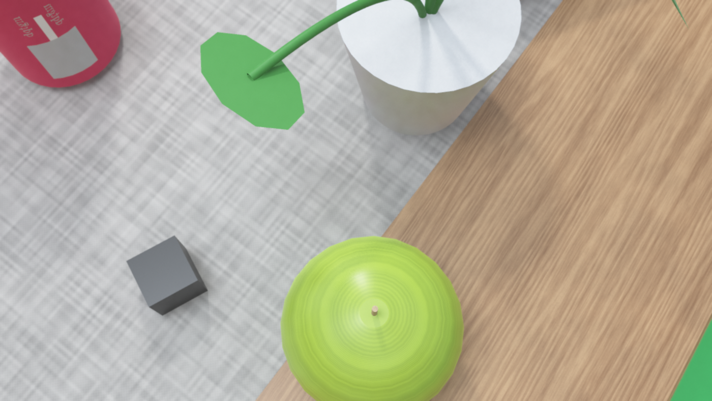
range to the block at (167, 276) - 351 mm
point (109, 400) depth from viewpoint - 358 mm
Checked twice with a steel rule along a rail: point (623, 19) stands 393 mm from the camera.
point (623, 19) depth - 393 mm
